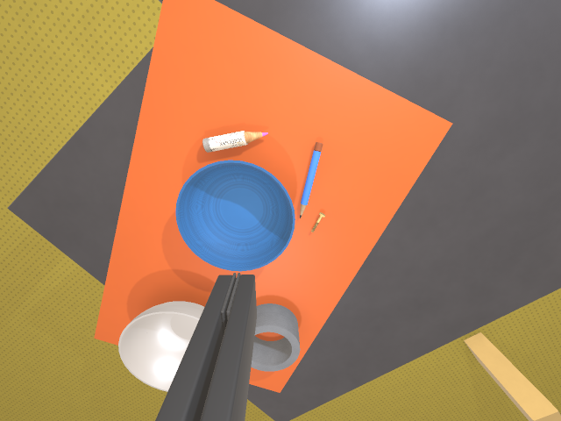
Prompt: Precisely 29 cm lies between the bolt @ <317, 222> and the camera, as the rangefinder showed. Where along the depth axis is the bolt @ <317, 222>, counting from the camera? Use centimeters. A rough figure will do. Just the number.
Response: 29

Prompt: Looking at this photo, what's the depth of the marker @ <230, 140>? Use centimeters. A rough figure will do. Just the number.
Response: 25

